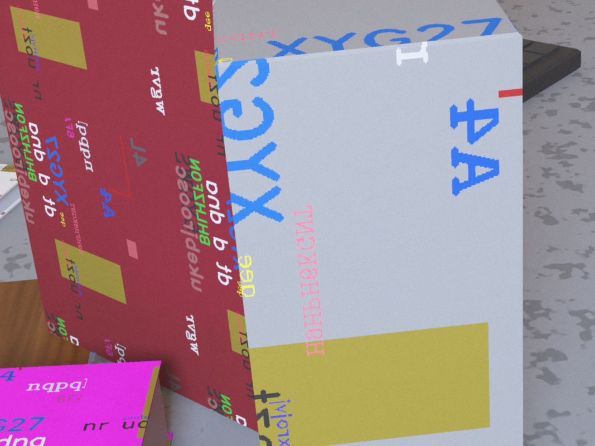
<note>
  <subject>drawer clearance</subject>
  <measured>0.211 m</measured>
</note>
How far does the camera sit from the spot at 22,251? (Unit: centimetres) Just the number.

63.5

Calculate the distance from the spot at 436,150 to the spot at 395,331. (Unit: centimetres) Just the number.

4.9

